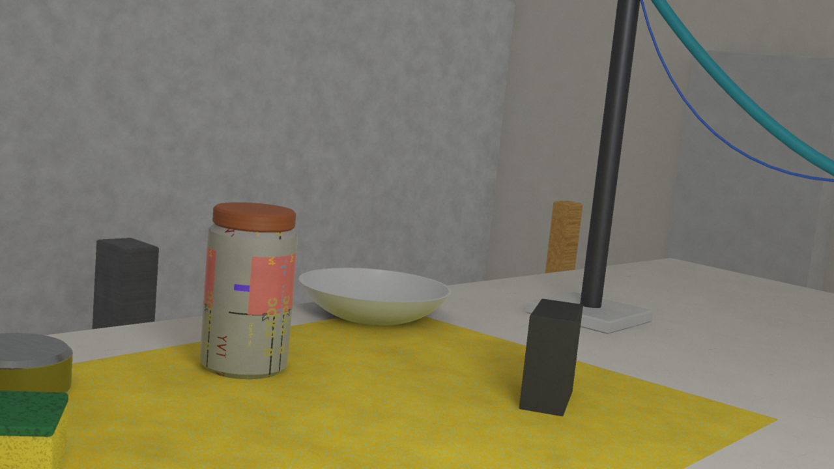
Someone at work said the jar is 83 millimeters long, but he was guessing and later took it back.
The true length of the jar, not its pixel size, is 148 millimeters.
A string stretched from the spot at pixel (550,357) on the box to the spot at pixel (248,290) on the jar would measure 255 millimeters.
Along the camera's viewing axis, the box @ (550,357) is 858 millimeters out.
